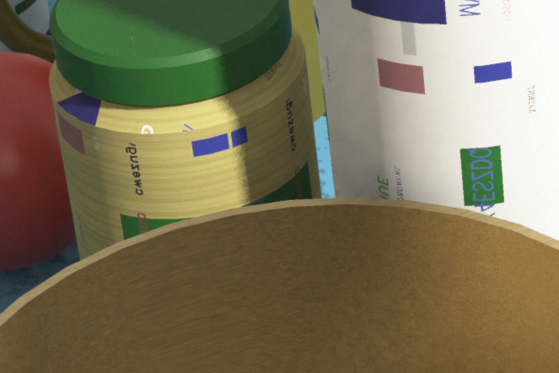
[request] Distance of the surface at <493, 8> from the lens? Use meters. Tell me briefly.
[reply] Somewhere near 0.621 metres.
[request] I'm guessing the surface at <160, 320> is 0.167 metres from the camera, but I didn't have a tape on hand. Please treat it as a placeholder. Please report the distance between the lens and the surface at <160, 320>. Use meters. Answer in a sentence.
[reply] The camera is 0.655 metres from the surface at <160, 320>.
